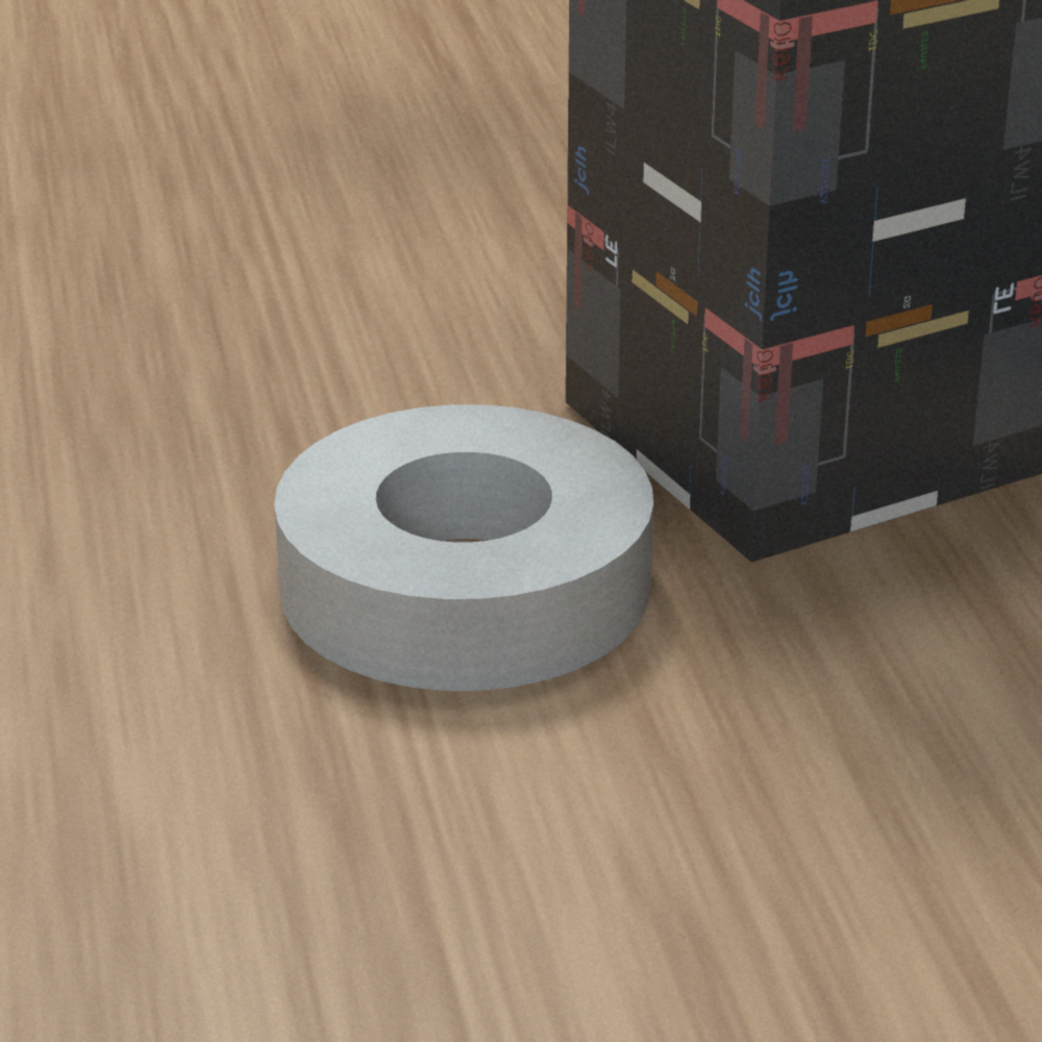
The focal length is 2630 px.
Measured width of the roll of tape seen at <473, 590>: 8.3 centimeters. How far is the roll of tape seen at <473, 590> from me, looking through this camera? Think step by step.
Actual size = 8.3 cm (your figure)
Edges: (277, 547), (651, 547)
Size in pixels = 651 - 277 = 374 px
Distance = focal length × actual size / size in pixels = 2630 × 8.3 / 374 = 58.4 cm
